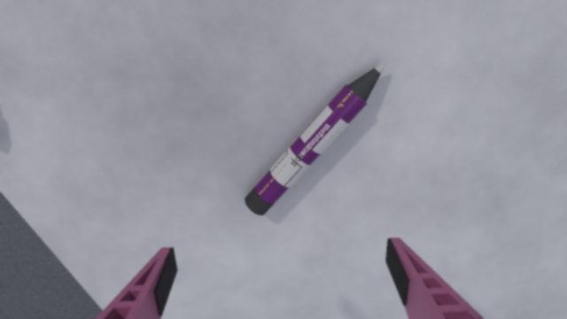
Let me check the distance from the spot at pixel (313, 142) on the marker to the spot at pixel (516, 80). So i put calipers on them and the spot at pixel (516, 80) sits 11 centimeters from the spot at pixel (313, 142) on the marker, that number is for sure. 11 centimeters.
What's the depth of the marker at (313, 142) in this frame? 19.9 centimeters.
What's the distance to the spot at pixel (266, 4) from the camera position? 18.6 centimeters.
